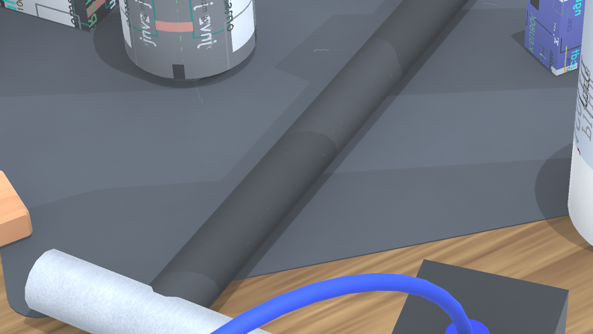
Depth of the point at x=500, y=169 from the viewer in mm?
It's about 747 millimetres away.
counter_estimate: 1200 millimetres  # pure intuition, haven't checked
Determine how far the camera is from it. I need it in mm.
Roughly 747 millimetres.
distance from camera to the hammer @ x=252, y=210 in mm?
Maybe 697 millimetres.
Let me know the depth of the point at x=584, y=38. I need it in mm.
Approximately 661 millimetres.
